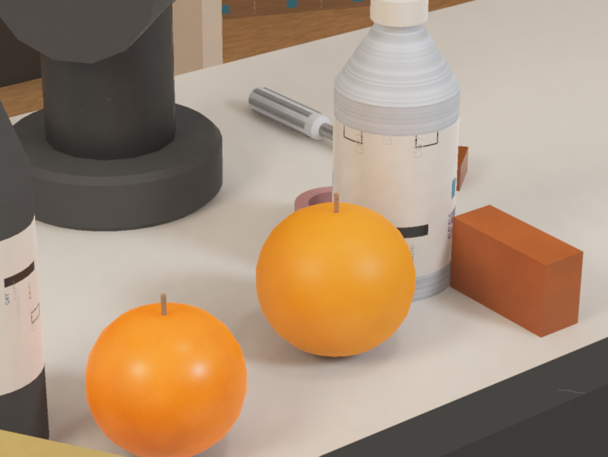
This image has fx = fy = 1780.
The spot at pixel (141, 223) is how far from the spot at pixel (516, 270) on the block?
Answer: 235 mm.
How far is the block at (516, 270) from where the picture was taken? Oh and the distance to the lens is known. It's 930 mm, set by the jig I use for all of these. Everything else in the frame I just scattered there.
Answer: 930 mm.
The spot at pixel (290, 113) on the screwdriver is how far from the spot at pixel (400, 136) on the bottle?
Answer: 263 mm.
